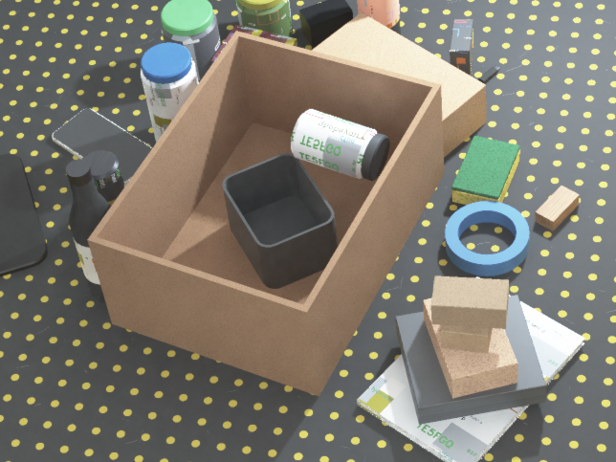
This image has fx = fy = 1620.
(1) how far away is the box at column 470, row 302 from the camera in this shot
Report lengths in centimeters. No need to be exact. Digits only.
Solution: 188
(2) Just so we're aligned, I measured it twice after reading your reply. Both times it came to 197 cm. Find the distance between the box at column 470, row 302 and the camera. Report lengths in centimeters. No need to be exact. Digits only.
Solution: 197
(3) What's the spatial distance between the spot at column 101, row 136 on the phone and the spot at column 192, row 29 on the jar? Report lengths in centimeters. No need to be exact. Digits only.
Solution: 21
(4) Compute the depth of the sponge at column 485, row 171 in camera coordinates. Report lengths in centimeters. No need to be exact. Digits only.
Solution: 229
